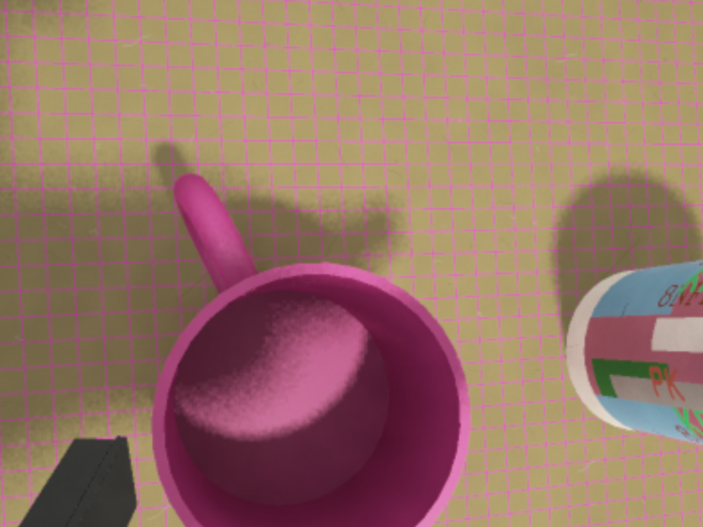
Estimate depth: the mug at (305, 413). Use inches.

Roughly 10.9 inches

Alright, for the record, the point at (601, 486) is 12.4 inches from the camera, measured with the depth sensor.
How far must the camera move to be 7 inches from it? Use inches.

5.4 inches

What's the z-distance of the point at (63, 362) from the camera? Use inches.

Roughly 10.9 inches

